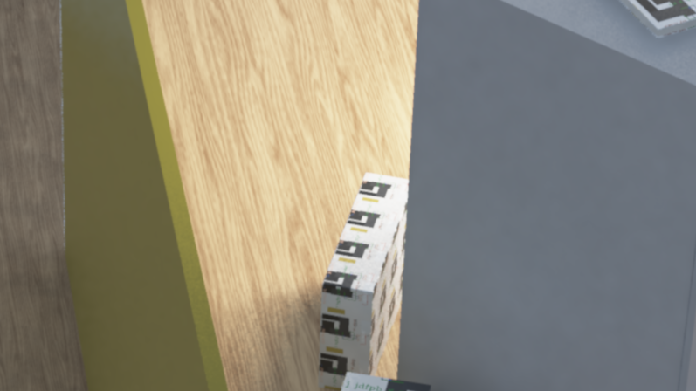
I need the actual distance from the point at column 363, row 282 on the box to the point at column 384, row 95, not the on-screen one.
Approximately 0.59m.

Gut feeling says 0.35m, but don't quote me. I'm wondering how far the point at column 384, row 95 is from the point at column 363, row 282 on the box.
Approximately 0.59m.

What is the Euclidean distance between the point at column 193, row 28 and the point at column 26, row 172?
Approximately 1.22m.

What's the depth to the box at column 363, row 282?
Approximately 3.82m.

